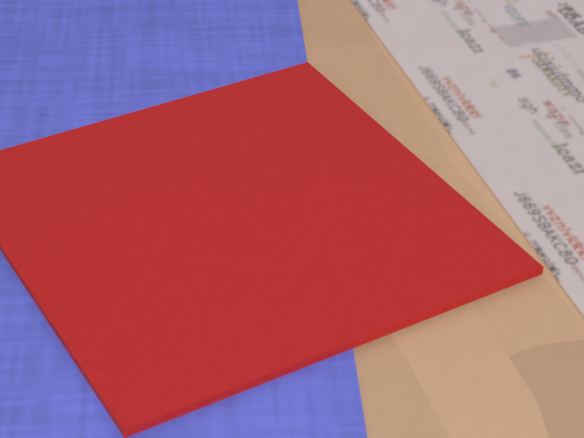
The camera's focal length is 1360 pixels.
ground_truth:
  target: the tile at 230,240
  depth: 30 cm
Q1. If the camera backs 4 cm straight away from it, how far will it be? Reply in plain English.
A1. That would be 34 cm.

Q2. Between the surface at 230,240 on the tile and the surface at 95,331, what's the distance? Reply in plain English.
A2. I get 4 cm.

